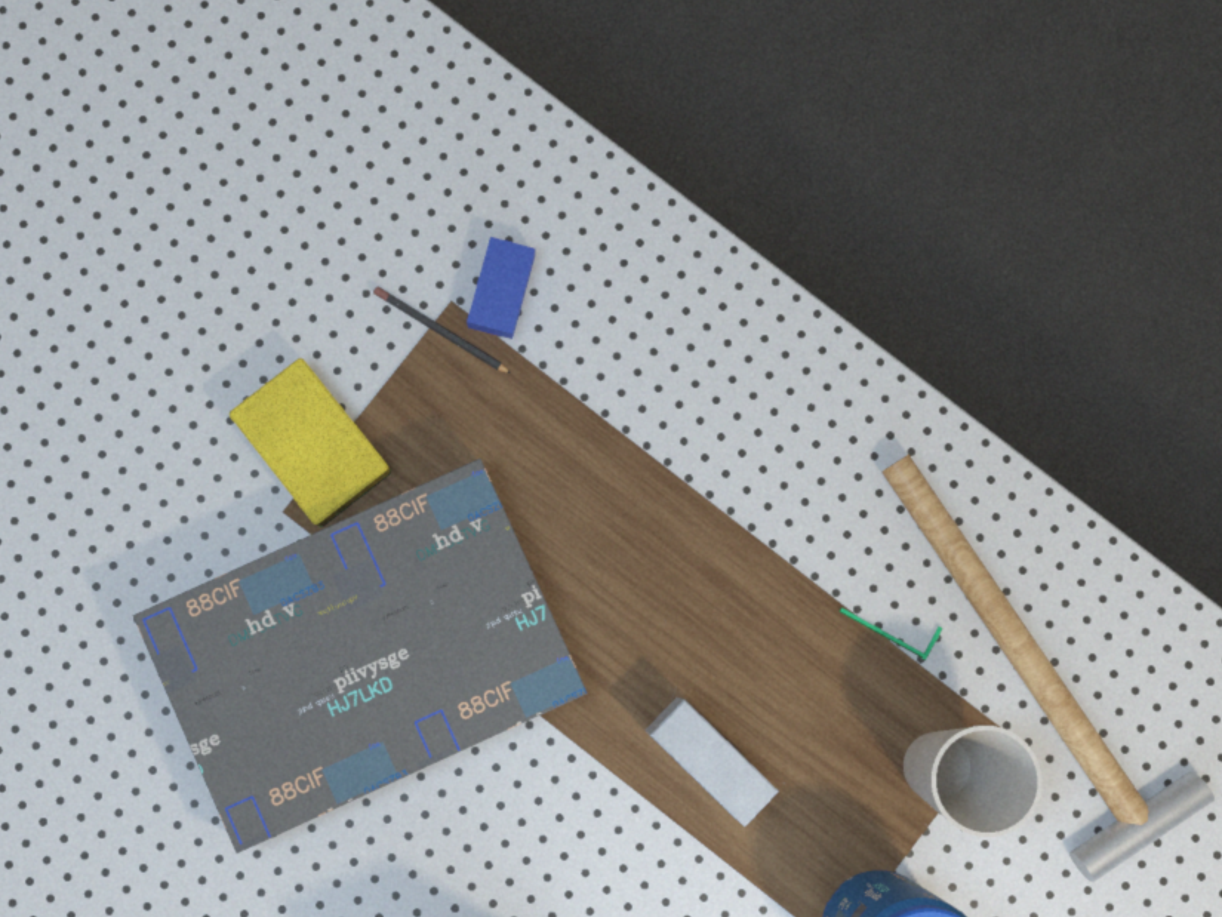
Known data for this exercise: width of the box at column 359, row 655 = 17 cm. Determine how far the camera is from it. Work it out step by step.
Real span ~ 17.0 cm, as given
Endpoints: (305, 538), (411, 773)
Span in the image = sqrt((411 - 305)**2 + (773 - 538)**2) = 258 px
Focal length ~ 1400 px
Distance from the camera = focal length * real span / span in the image = 1400 * 17.0 / 258 = 92.2 cm
